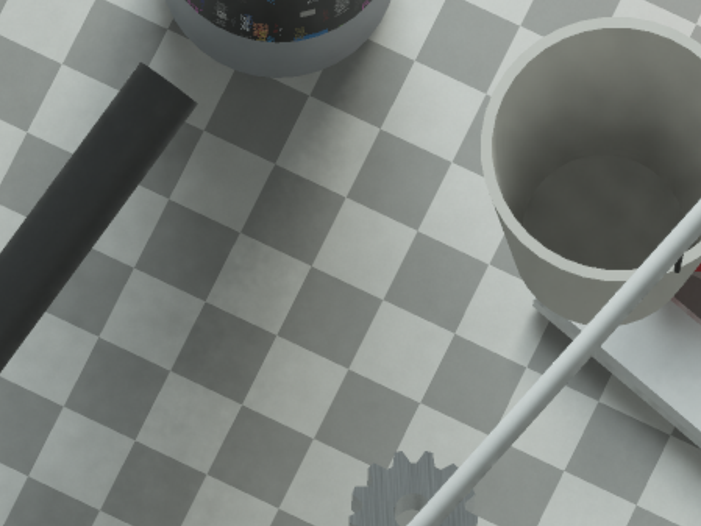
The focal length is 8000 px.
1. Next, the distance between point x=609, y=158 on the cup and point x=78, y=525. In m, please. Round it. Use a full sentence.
The Euclidean distance from point x=609, y=158 on the cup to point x=78, y=525 measures 0.4 metres.
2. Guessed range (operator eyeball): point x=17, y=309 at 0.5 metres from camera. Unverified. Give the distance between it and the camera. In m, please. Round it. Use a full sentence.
Relative to the camera, point x=17, y=309 sits at a depth of 2.4 metres.
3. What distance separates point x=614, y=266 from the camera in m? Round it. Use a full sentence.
The distance from the camera to point x=614, y=266 is 2.2 metres.
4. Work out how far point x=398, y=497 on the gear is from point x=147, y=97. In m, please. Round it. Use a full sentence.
The vector from point x=398, y=497 on the gear to point x=147, y=97 has a length of 0.4 metres.
